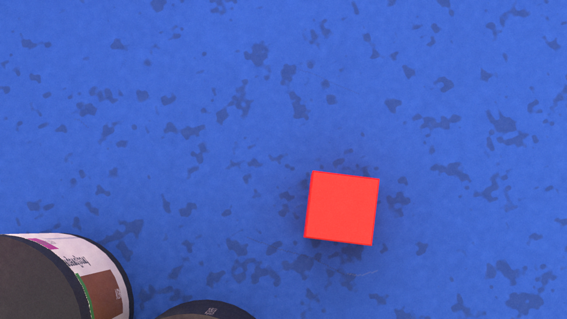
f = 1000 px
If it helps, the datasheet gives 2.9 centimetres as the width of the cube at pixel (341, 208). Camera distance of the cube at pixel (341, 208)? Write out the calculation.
True size ≈ 2.9 cm (given)
Edges: (307, 203), (375, 212)
Size in the image = √((375 - 307)² + (212 - 203)²) = 69 px
Depth = focal length · true size / size in the image = 1000 · 2.9 / 69 = 42.0 cm
